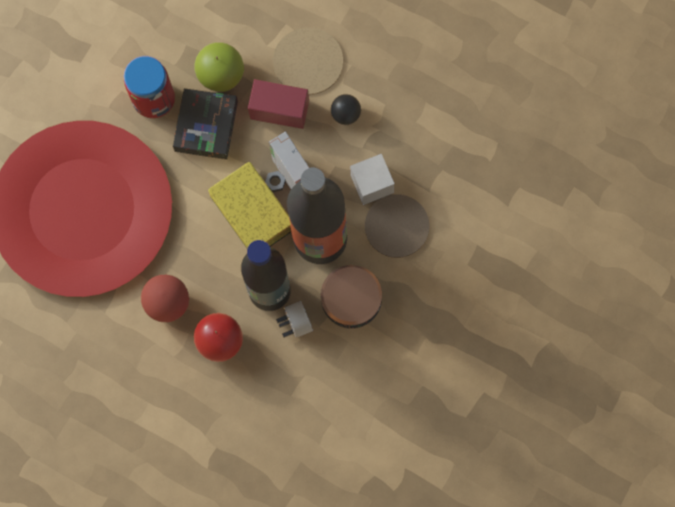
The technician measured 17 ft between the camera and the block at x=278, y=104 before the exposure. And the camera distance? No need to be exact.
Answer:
17 ft
